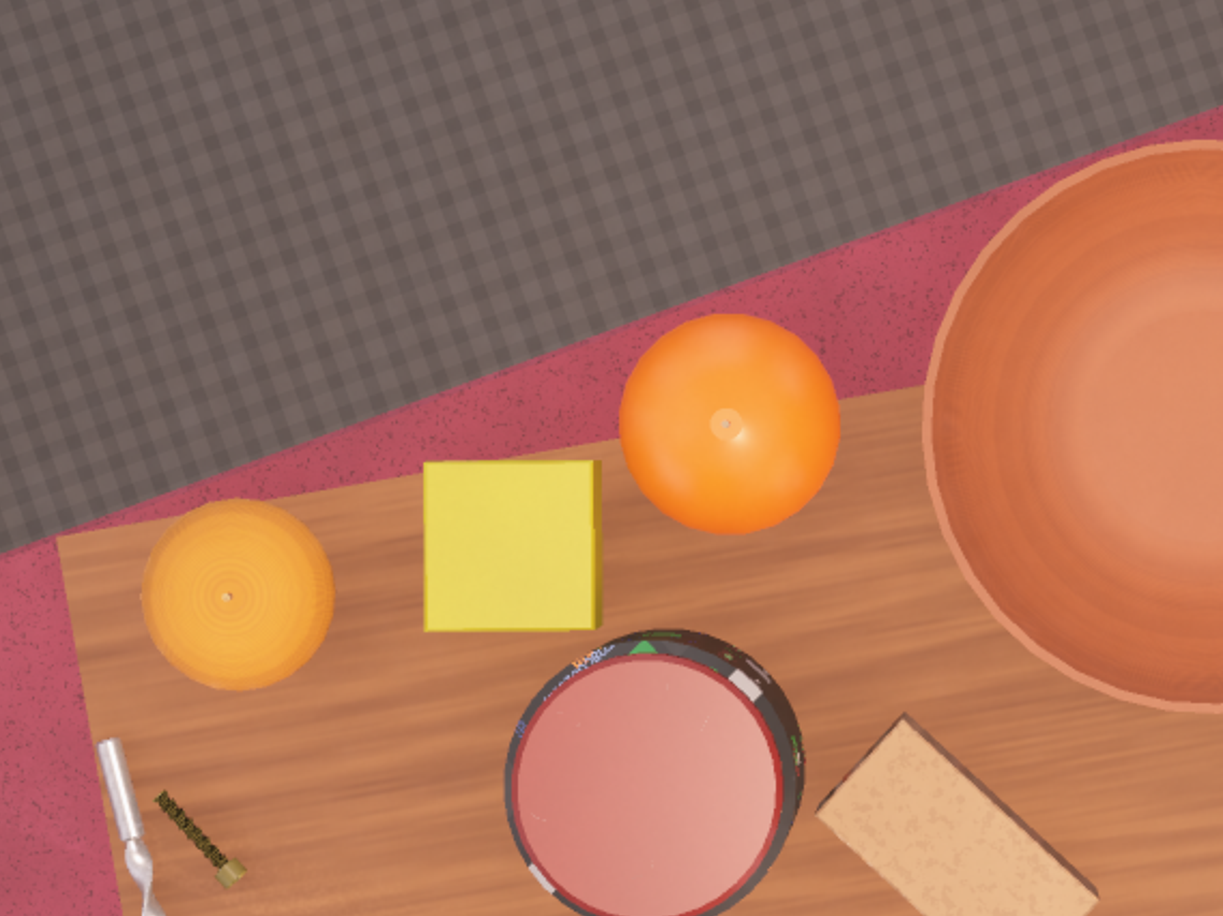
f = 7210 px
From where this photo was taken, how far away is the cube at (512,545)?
7.4 ft
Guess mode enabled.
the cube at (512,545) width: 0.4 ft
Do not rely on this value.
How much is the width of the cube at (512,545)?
0.2 ft
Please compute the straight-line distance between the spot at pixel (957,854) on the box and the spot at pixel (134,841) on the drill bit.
0.9 ft
